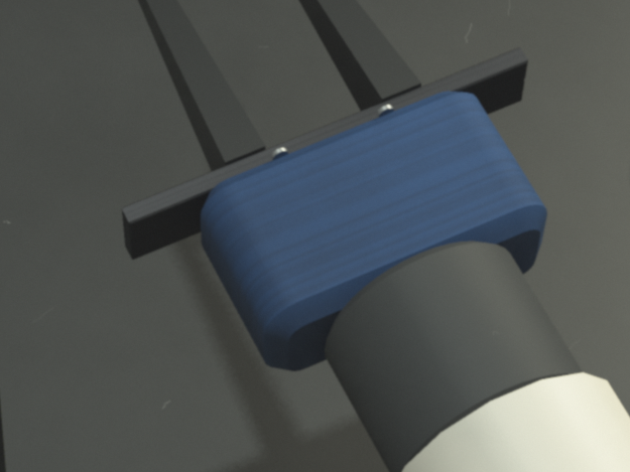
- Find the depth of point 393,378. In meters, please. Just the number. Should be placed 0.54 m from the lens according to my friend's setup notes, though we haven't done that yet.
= 0.664
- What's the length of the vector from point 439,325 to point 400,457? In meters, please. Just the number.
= 0.037
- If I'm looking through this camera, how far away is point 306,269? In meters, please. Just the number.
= 0.682
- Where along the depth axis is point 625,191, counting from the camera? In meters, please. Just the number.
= 0.935
